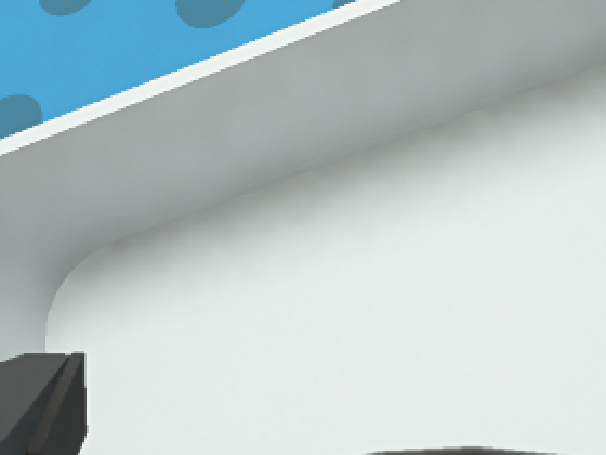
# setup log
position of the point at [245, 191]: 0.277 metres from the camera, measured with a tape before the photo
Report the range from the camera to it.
0.277 metres.
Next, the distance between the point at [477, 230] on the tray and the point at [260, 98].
0.054 metres.
